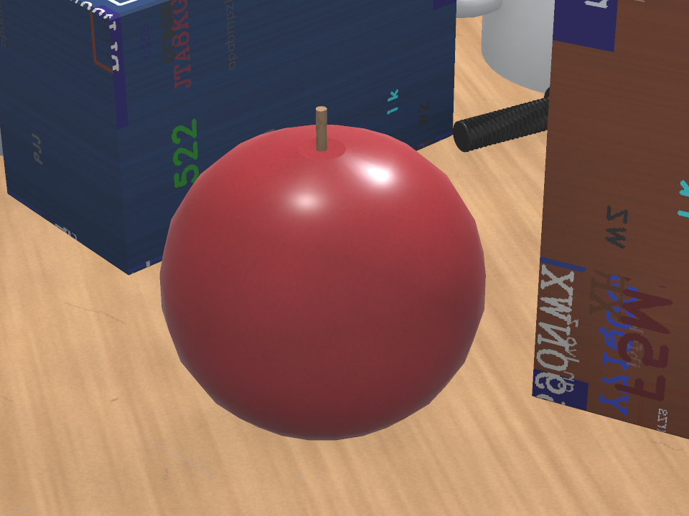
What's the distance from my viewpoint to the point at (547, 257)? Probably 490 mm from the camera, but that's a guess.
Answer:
448 mm.
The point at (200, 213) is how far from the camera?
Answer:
430 mm.
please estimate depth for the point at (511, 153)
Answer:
578 mm.
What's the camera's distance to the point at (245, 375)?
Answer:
424 mm.
